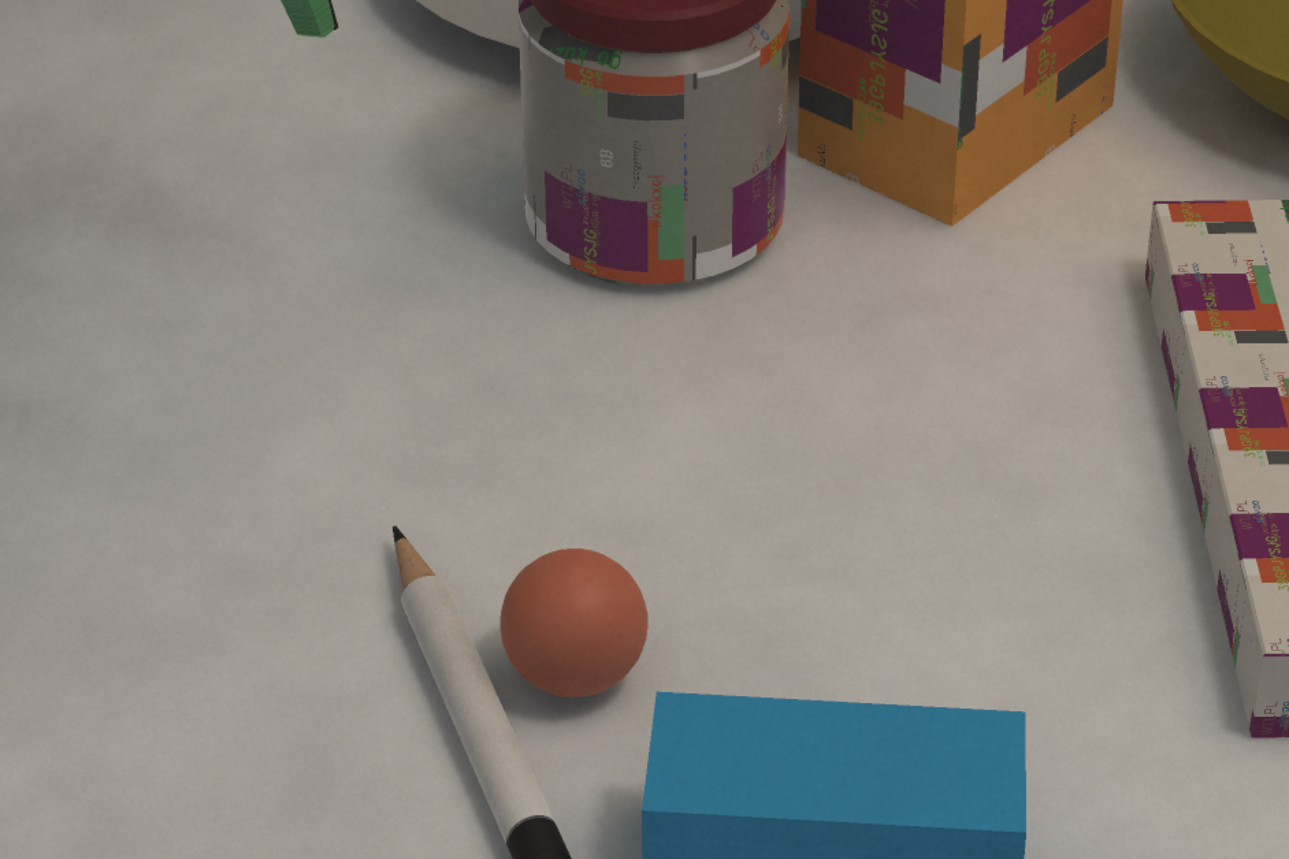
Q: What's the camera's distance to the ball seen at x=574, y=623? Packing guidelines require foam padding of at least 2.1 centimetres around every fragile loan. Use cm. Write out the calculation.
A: Real span ≈ 4.0 cm
Opposite edges: (500, 623), (646, 623)
Span in pixels = 646 - 500 = 146 px
Focal length ≈ 3190 px
Distance from the camera = focal length * real span / span in pixels = 3190 * 4.0 / 146 = 87.4 cm
